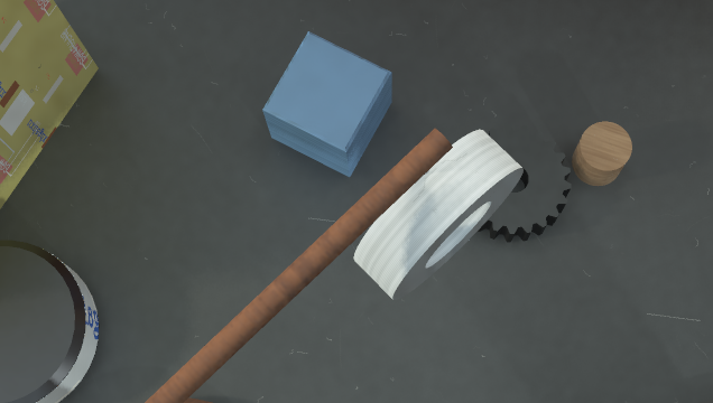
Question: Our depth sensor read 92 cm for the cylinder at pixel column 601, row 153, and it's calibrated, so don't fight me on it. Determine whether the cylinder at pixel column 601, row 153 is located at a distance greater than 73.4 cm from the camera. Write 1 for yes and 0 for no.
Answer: 1

